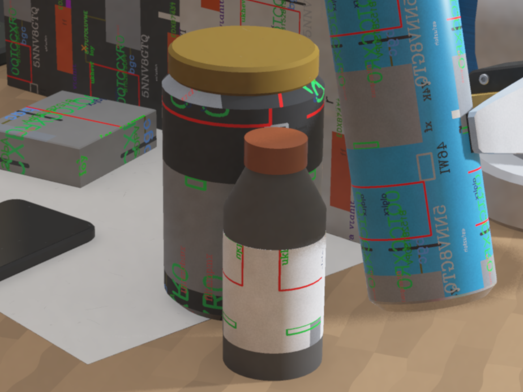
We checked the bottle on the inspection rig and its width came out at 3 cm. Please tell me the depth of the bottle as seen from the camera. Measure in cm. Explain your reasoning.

Real size ~ 3.0 cm, as given
Opposite edges: (223, 253), (325, 254)
Apparent size = sqrt((325 - 223)**2 + (254 - 253)**2) = 102 px
Focal length ~ 1670 px
Distance = focal length * real size / apparent size = 1670 * 3.0 / 102 = 49.1 cm
